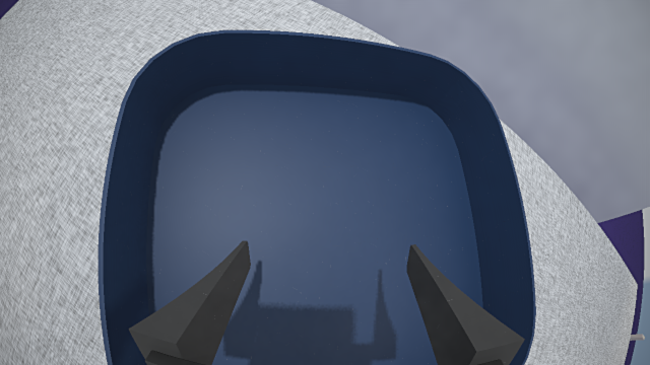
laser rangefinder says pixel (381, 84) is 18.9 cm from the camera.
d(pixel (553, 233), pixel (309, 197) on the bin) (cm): 25.6
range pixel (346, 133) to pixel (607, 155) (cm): 55.2
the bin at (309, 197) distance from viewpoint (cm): 16.1
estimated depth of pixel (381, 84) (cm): 18.9
